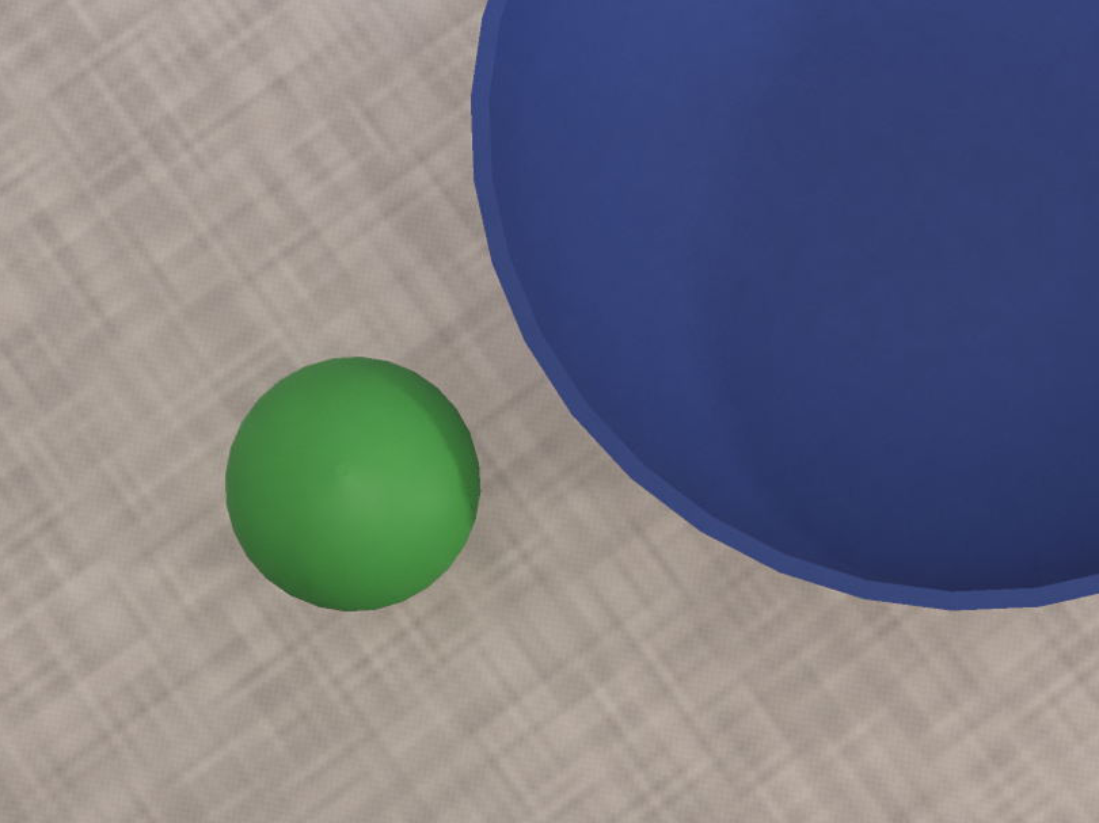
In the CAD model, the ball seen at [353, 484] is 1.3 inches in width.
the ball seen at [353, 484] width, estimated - 1.3 inches
